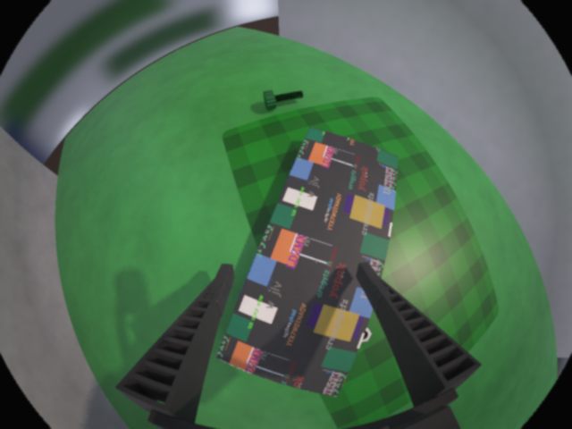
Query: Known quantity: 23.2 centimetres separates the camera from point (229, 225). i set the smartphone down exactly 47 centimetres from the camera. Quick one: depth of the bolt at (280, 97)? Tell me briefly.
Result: Seen from the camera, the bolt at (280, 97) lies at a depth of 28.9 centimetres.
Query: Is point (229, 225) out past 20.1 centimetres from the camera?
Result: yep
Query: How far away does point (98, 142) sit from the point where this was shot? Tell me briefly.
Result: Seen from the camera, point (98, 142) lies at a depth of 31.6 centimetres.
